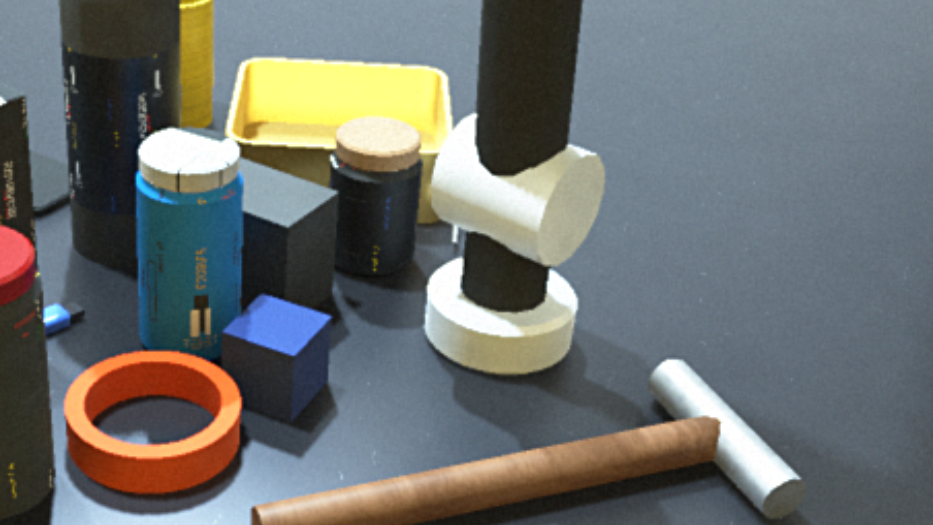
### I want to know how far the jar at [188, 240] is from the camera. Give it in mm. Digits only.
756

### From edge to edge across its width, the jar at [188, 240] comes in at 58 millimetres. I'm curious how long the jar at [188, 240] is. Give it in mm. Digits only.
133

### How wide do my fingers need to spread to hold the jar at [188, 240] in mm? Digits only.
58

